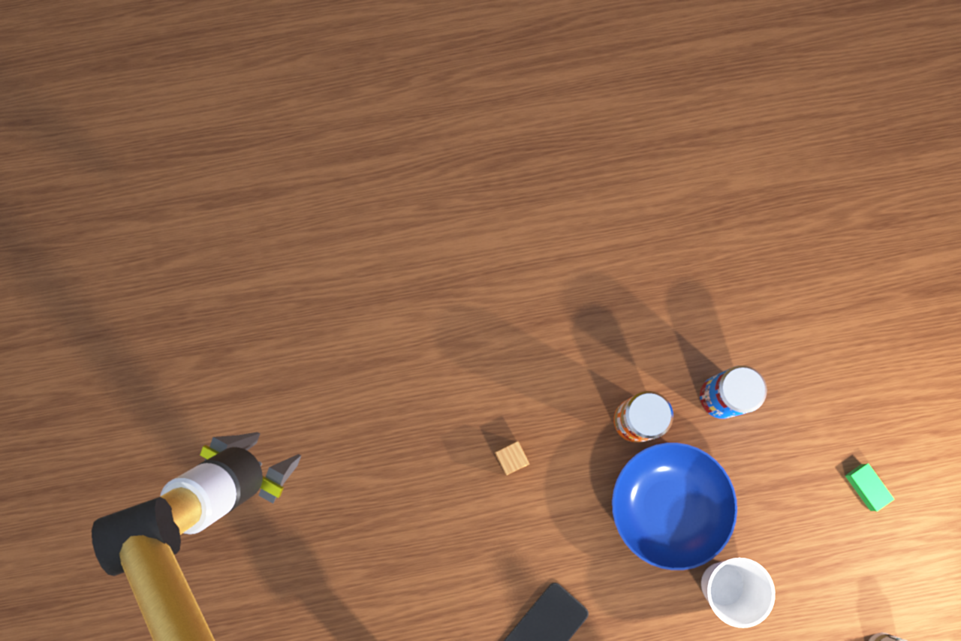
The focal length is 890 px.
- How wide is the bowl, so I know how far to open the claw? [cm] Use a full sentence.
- In reality, the bowl is 18 cm wide.
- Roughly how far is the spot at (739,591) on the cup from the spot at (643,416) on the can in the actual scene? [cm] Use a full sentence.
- From the spot at (739,591) on the cup to the spot at (643,416) on the can it is 31 cm.
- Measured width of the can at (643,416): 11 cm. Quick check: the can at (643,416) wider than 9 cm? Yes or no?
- Yes.
